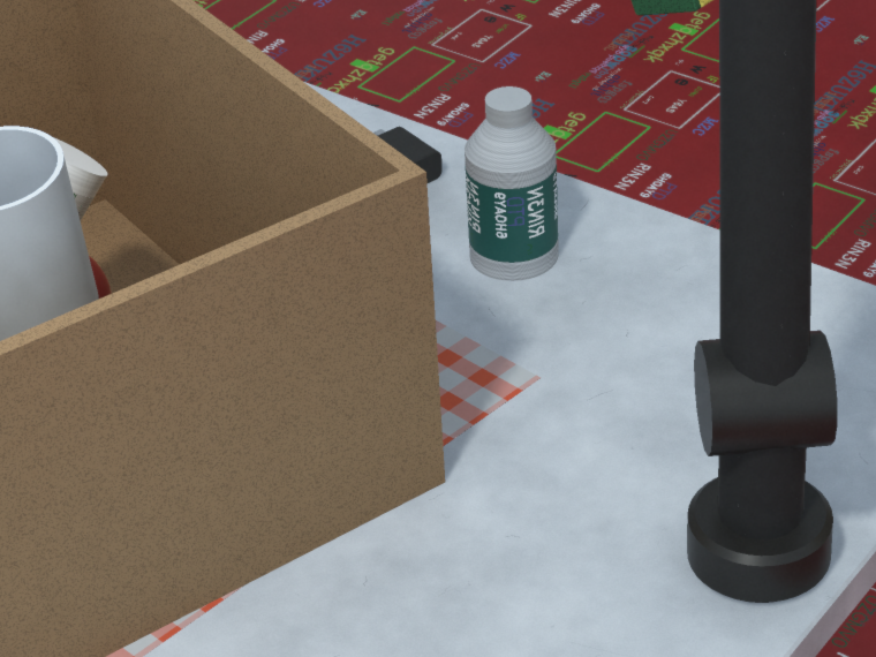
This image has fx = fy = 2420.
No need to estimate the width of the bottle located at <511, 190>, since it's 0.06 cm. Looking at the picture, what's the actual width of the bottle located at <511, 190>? 0.06 cm can't be right. It looks like about 0.06 m.
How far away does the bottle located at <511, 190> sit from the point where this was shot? About 1.56 m.
